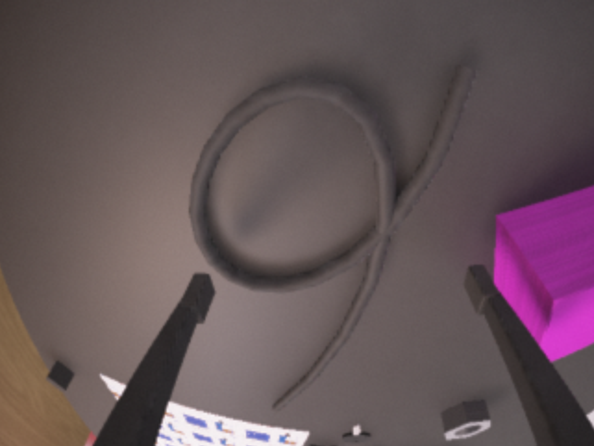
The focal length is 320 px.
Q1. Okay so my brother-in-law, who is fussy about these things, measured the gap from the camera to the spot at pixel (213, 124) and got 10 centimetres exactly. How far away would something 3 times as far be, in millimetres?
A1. 300 millimeters

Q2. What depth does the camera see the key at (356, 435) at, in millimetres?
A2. 232 millimeters

